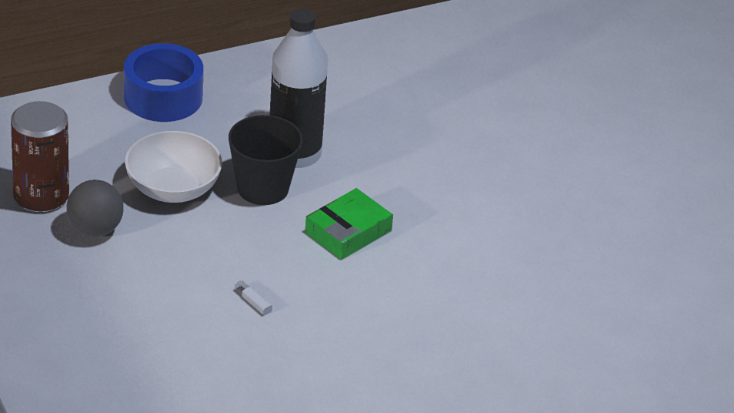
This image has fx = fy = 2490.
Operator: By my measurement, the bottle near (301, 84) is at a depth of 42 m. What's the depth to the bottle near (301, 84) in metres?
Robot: 42 m can't be right. It looks like about 2.97 m.
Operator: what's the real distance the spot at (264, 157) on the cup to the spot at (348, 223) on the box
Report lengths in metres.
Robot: They're about 0.16 m apart.
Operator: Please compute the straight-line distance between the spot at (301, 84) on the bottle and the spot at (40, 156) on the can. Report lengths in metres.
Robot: Estimated: 0.32 m.
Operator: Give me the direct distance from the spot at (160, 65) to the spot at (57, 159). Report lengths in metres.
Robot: Roughly 0.29 m.
